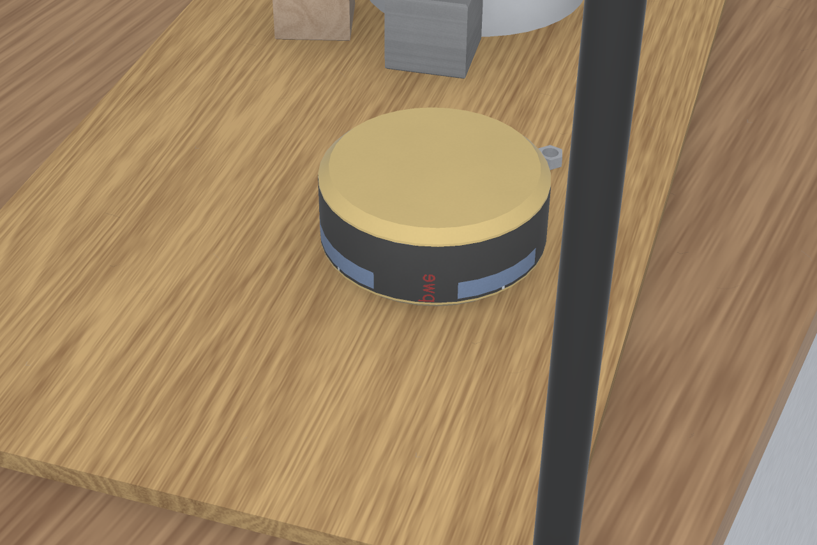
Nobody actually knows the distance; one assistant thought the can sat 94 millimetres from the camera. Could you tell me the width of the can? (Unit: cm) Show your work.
Depth ≈ 50.1 cm
Edge pixels: (319, 206), (548, 206)
Span in pixels = 548 − 319 = 229 px
Focal length ≈ 1400 px
Real span = depth × span in pixels / focal length = 50.1 × 229 / 1400 = 8.2 cm
